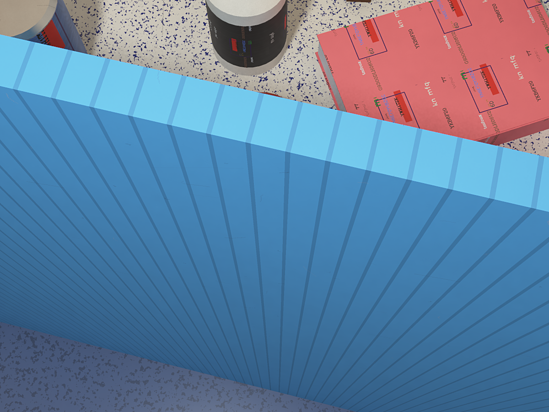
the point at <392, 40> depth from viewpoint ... 654 mm
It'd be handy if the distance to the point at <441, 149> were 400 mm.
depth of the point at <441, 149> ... 284 mm
